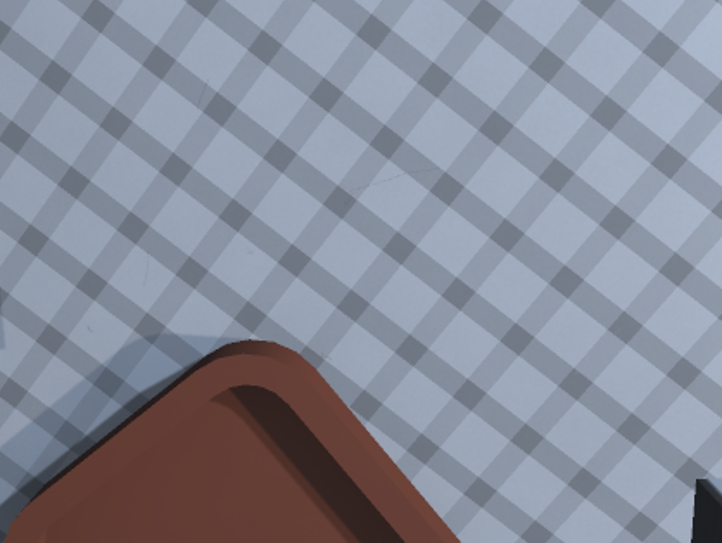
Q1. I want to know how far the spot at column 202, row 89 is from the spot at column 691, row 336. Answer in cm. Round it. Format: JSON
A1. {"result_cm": 12}

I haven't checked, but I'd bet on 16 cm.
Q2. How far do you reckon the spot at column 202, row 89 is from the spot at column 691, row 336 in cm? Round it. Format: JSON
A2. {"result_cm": 12}

